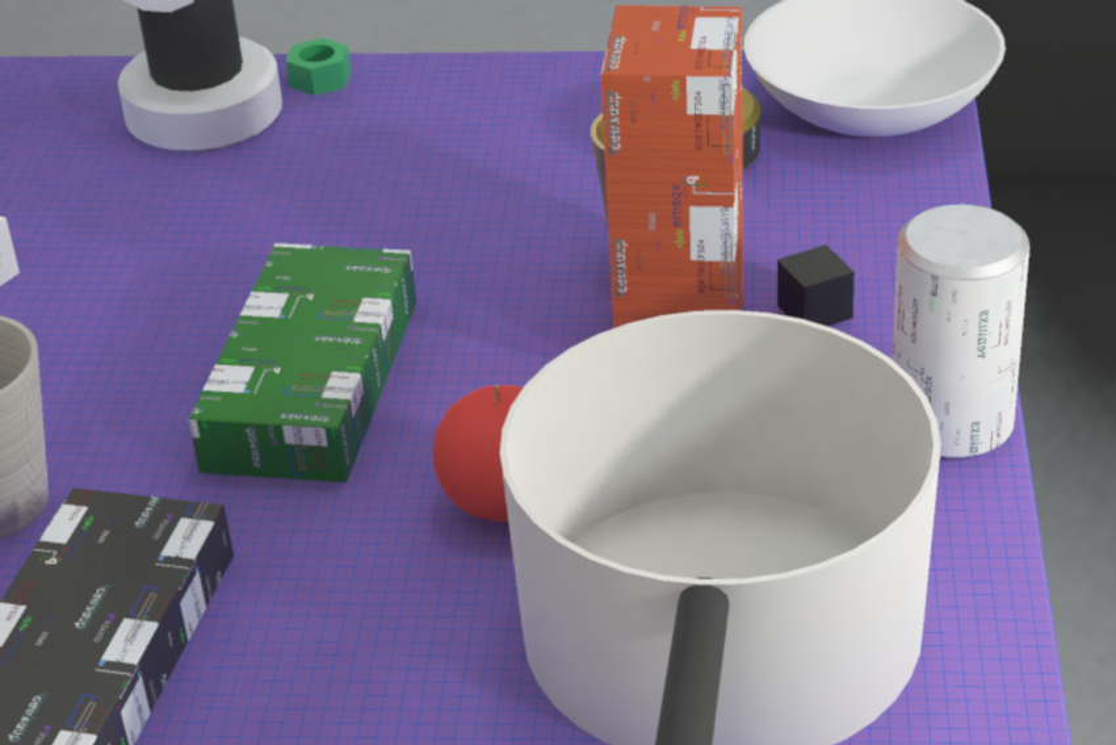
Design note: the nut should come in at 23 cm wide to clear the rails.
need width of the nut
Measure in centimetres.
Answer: 4.1
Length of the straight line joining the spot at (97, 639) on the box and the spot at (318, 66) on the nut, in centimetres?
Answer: 57.3
